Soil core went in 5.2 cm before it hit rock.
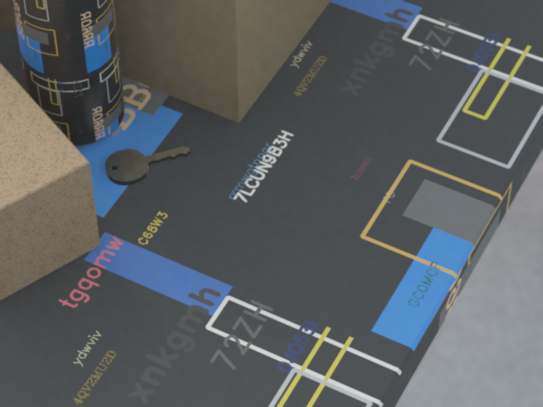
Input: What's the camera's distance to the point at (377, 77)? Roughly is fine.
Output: 99 cm from the camera.
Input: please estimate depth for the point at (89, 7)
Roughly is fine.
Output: Its depth is about 88 cm.
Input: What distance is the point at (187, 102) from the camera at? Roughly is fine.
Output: 98 cm.
